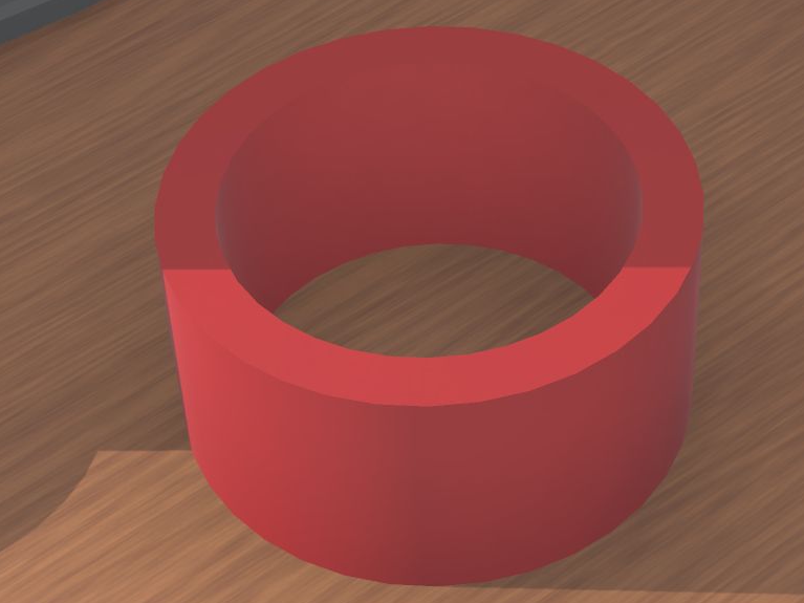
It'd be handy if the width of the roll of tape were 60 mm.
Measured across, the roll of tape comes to 93 mm.
